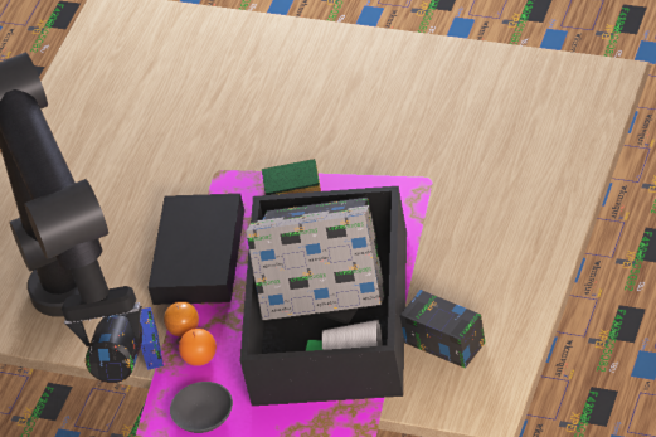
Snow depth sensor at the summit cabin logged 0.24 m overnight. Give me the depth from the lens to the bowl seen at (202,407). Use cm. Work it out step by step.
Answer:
Physical size ~ 10.5 cm
Edge pixels: (170, 407), (232, 407)
Size in pixels = 232 - 170 = 62 px
Focal length ~ 2740 px
Distance from the camera = focal length * physical size / size in pixels = 2740 * 10.5 / 62 = 464.0 cm
